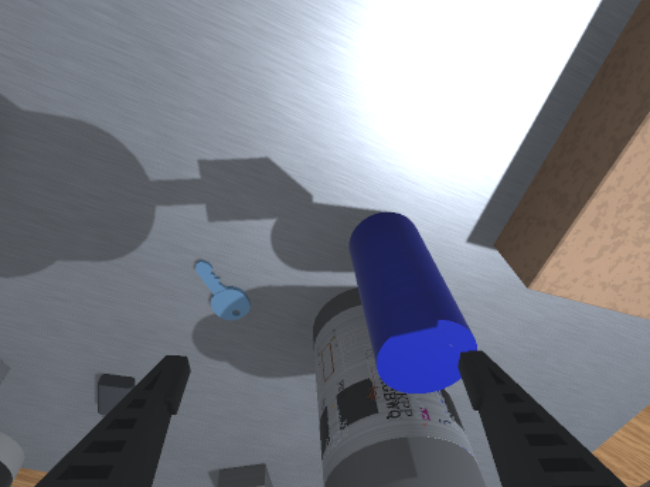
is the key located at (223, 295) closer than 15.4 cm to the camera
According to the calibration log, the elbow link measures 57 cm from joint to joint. Nope
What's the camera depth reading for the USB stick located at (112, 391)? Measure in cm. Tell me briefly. 24.1 cm.
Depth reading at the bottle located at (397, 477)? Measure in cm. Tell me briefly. Looks like 13.7 cm.
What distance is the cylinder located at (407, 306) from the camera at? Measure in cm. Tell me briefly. About 14.7 cm.
